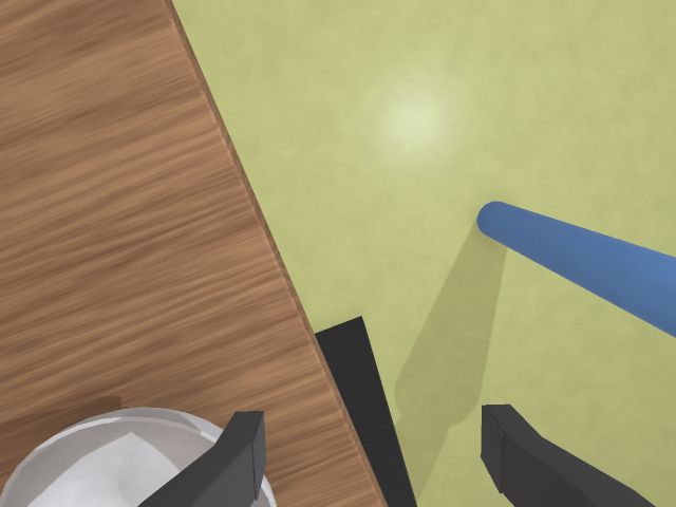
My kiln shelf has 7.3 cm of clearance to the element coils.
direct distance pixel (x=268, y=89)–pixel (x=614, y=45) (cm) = 79.9
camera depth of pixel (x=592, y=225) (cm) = 118
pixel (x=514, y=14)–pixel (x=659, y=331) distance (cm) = 89.9
